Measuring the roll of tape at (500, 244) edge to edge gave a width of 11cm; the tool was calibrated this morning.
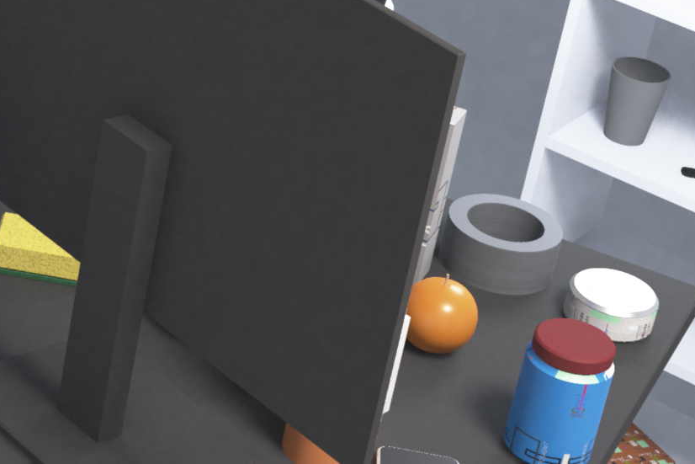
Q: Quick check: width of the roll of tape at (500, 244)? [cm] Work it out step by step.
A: Physical size = 11.0 cm (from the question)
So the width is 11.0 cm.
